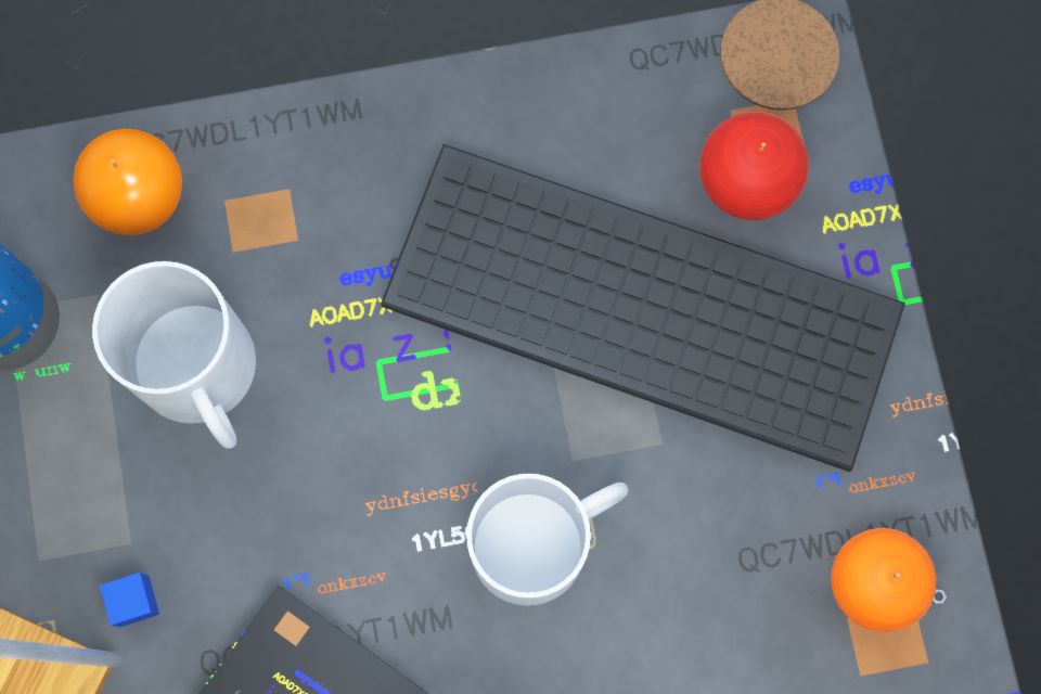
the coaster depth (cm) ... 121.2
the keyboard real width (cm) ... 13.1
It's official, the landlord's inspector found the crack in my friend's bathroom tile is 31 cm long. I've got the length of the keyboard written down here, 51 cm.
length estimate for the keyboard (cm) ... 51
